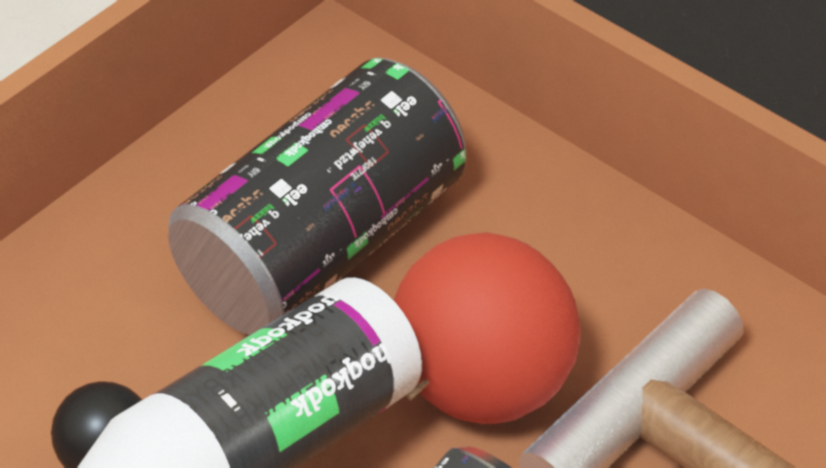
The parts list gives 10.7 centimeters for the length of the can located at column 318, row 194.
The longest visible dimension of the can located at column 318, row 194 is 10.7 centimeters.
